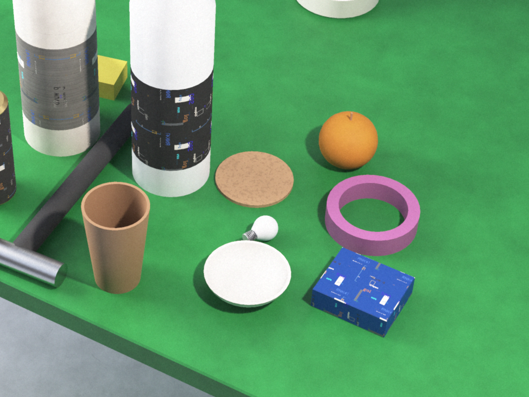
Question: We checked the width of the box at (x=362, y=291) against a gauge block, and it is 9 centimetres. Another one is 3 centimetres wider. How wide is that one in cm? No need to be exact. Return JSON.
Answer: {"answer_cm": 12}

